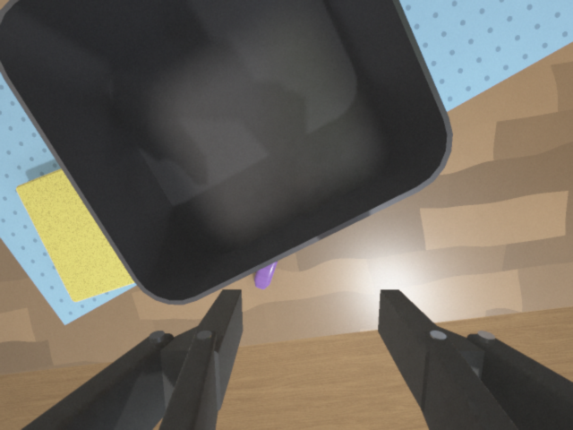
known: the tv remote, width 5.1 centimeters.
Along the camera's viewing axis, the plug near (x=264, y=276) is 24.6 centimeters out.
